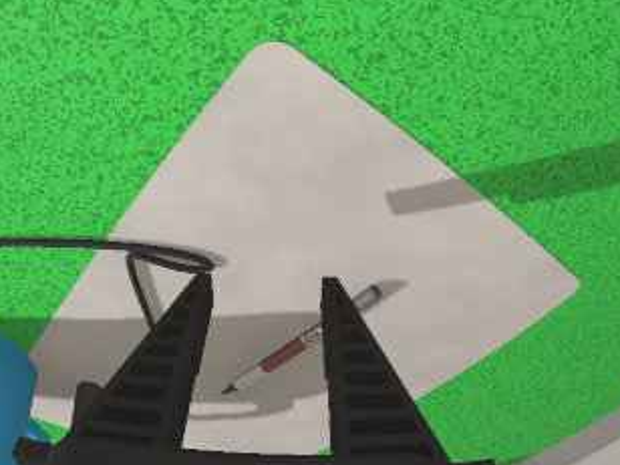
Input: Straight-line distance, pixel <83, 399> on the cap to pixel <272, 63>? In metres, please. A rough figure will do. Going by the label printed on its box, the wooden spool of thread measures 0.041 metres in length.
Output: 0.23
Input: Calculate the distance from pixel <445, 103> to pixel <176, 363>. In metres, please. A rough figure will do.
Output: 0.13
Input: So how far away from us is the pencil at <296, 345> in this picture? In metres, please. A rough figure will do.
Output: 0.25
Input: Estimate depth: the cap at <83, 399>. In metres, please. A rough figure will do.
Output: 0.26
